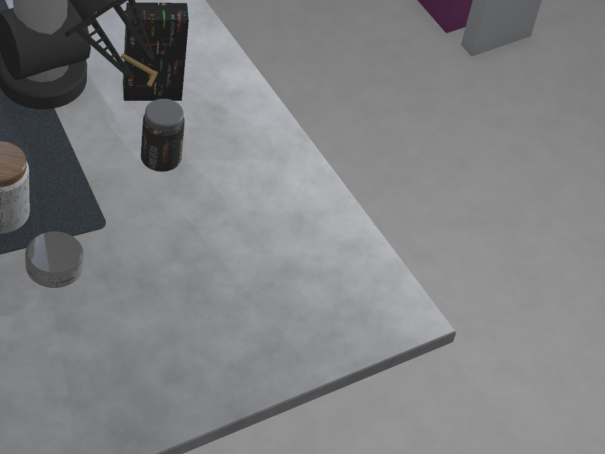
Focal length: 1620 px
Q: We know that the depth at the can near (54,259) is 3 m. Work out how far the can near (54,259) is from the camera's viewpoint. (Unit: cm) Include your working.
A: Distance from the camera = 300.0 cm (as stated)
So the depth is 300.0 cm.
